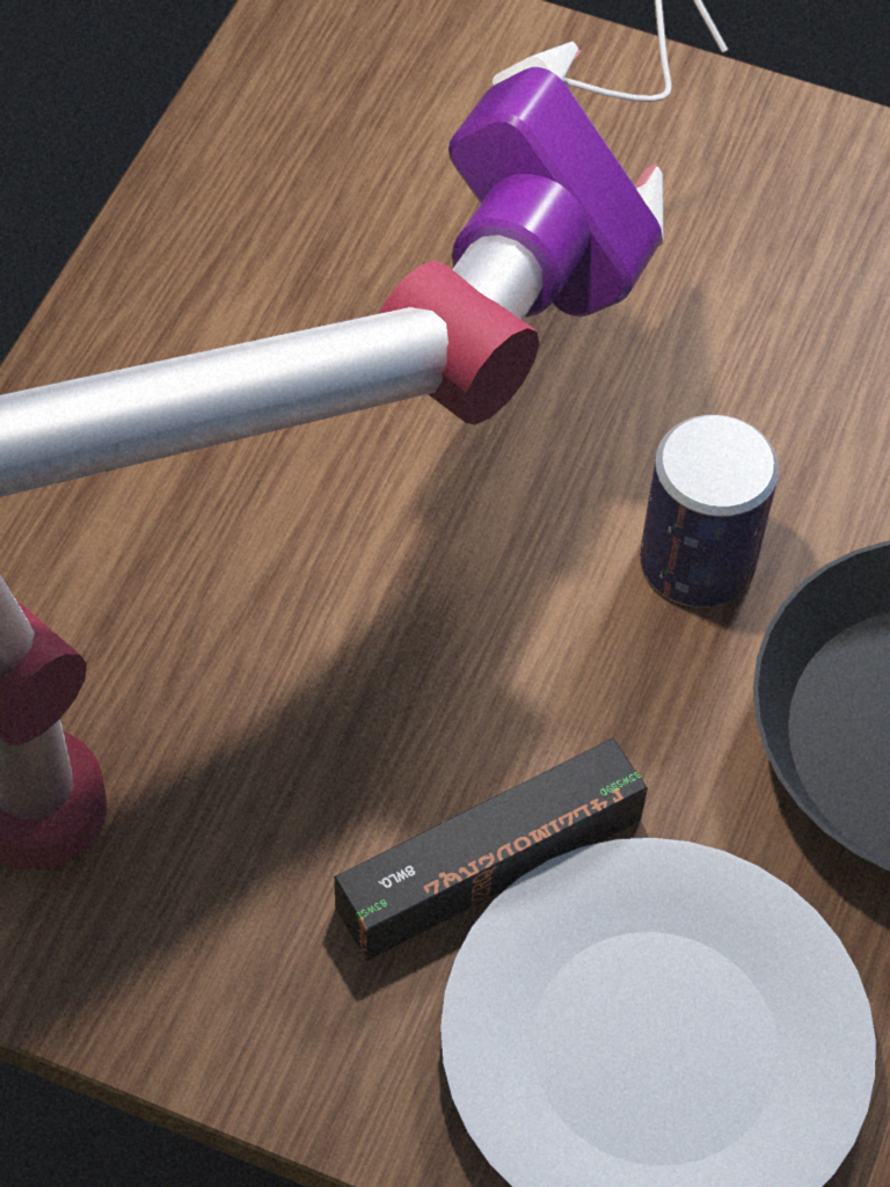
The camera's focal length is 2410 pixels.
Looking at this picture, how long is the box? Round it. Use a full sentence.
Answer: The longest visible dimension of the box is 19 centimetres.
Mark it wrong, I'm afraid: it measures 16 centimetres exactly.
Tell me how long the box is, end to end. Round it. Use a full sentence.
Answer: The true length of the box, not its pixel size, is 16 centimetres.
